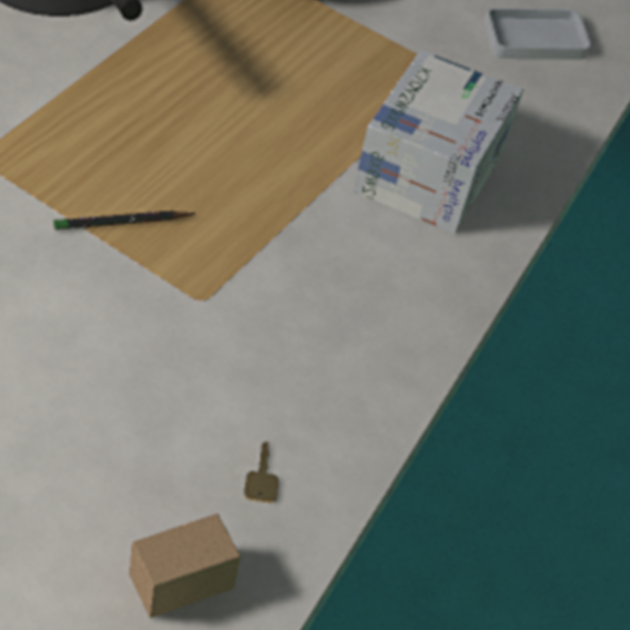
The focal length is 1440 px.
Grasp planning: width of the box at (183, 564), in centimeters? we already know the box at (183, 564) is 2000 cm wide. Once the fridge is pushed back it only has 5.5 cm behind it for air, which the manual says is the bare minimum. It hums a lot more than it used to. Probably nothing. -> Roughly 8.1 cm. The 2000 cm figure must have the wrong number or unit.
